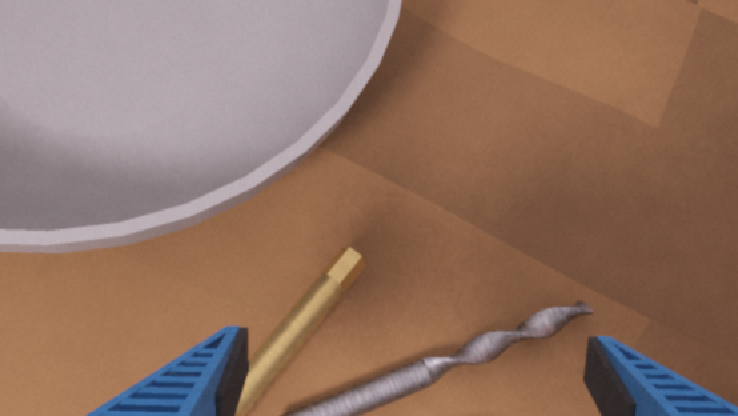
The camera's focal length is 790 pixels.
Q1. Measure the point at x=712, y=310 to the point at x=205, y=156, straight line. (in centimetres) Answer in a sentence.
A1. The segment joining the point at x=712, y=310 and the point at x=205, y=156 has a length of 14.8 centimeters.

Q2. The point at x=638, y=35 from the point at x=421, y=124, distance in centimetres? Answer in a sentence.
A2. Going straight from the point at x=638, y=35 to the point at x=421, y=124 covers 8.3 centimeters.

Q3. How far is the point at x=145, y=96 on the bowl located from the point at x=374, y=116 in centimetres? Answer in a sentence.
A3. Going straight from the point at x=145, y=96 on the bowl to the point at x=374, y=116 covers 6.6 centimeters.

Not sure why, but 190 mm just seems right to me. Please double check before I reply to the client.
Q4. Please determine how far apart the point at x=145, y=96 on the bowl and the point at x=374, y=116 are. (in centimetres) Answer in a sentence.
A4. The Euclidean distance from the point at x=145, y=96 on the bowl to the point at x=374, y=116 measures 6.6 centimeters.

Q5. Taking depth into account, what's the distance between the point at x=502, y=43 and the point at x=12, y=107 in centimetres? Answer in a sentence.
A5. Going straight from the point at x=502, y=43 to the point at x=12, y=107 covers 14.6 centimeters.

